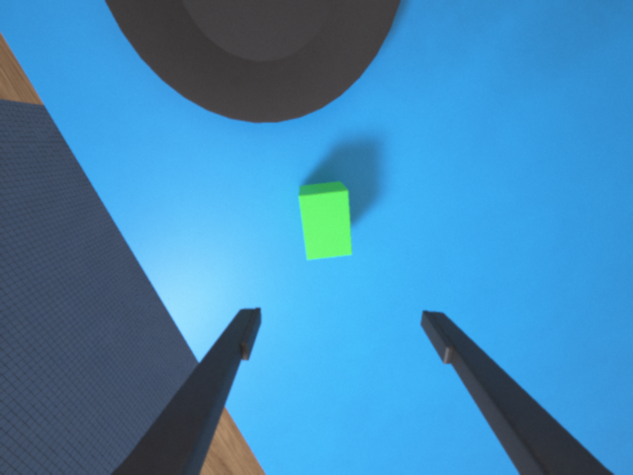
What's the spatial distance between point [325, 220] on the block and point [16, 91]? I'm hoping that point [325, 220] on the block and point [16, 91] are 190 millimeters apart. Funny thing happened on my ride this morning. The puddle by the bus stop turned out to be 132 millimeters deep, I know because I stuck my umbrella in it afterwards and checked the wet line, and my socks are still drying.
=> Straight line: 1338 millimeters.
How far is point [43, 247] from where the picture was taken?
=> Estimated at 473 millimeters.
